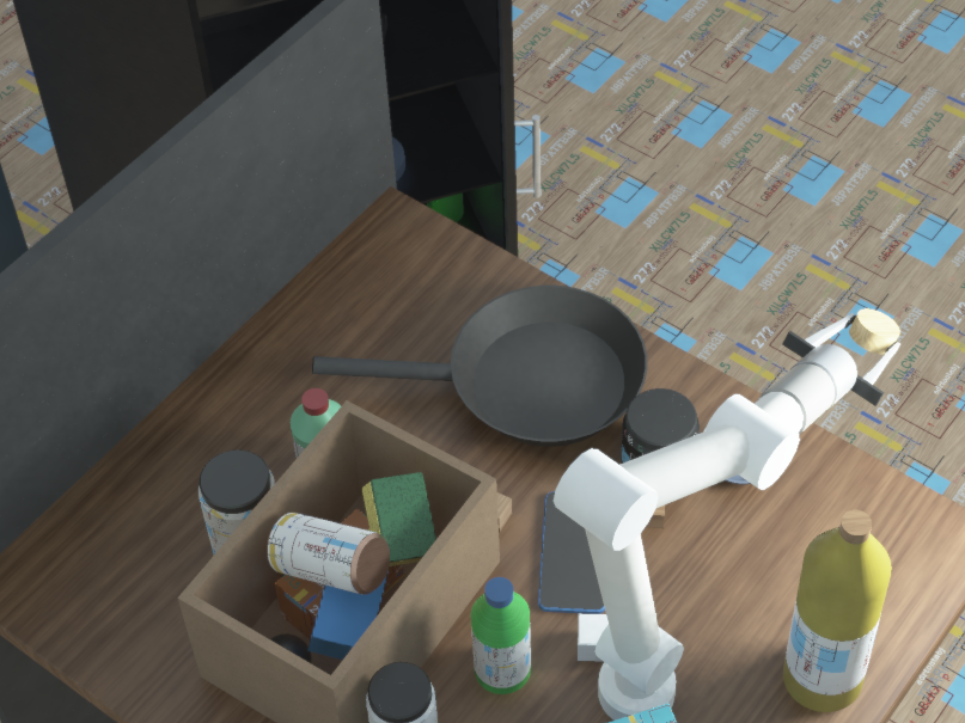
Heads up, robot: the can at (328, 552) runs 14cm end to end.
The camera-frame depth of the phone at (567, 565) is 234cm.
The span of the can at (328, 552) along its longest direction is 14cm.
